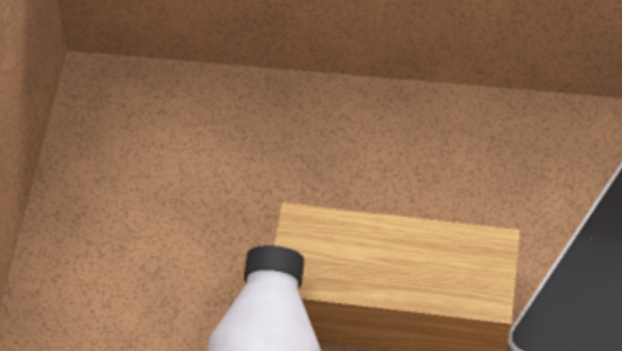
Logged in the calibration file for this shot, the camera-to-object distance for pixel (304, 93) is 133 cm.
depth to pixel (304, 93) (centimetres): 133
